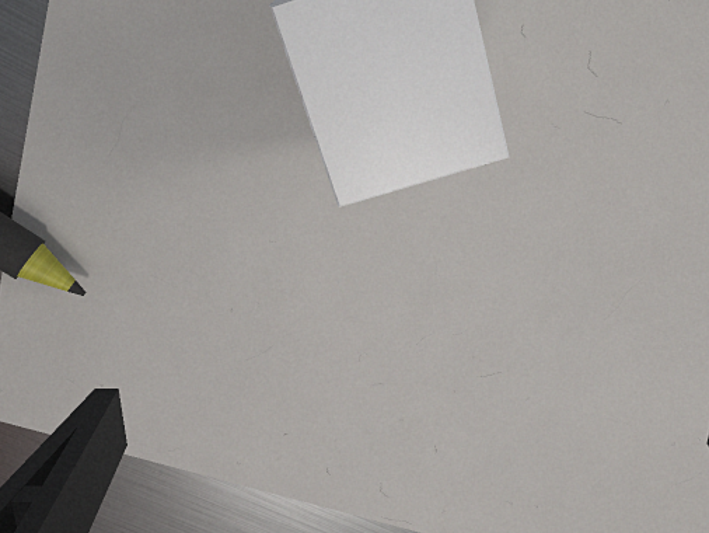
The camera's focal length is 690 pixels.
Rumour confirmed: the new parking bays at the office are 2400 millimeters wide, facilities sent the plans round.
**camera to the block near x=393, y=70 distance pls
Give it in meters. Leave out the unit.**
0.159

